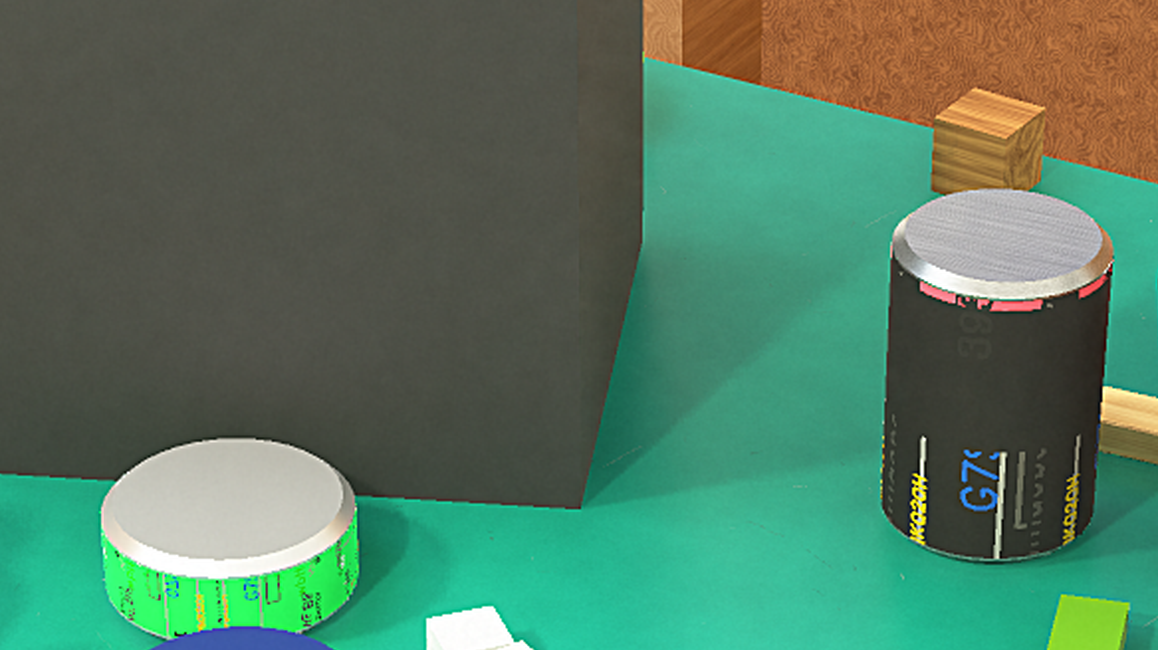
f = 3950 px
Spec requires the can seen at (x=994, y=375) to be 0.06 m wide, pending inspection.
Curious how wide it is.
I'd estimate 0.07 m.
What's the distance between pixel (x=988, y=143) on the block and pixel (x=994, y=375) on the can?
approx 0.27 m
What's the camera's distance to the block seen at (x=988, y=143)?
It's 1.56 m away.
